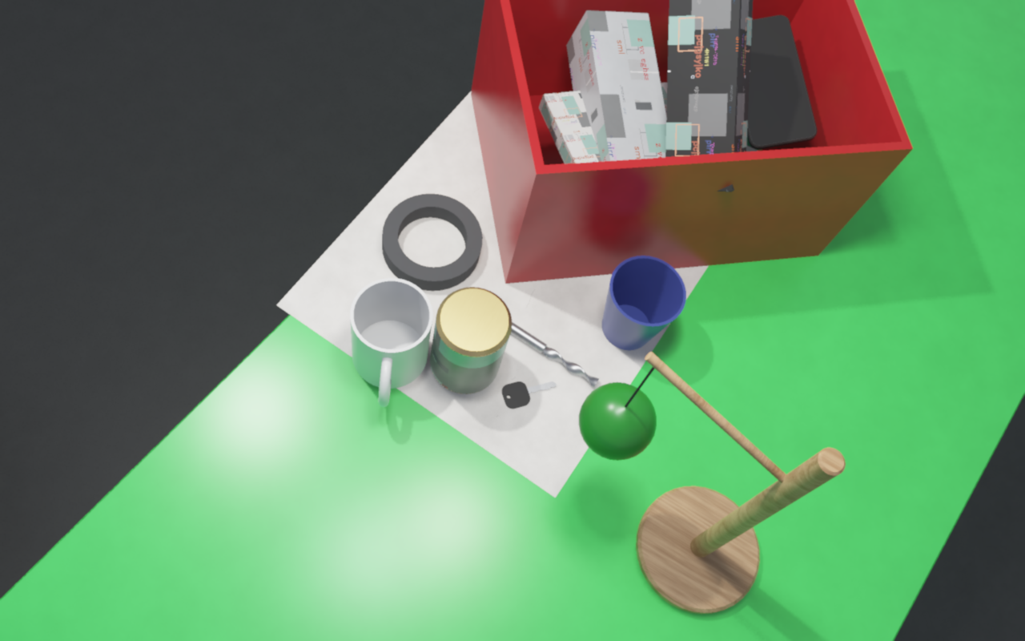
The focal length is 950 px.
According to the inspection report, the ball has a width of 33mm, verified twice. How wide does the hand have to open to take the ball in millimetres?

Width-wise, the ball comes in at 33 mm.

